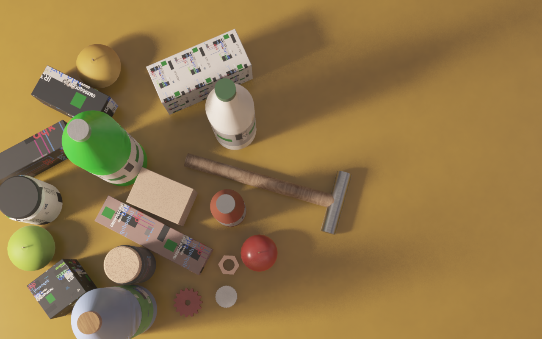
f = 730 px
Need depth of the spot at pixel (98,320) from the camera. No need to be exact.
98 centimetres.
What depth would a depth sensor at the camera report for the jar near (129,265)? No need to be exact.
115 centimetres.
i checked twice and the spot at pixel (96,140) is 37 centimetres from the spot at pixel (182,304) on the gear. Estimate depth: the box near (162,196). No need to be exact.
123 centimetres.
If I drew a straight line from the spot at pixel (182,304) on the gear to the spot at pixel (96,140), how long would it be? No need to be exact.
37 centimetres.
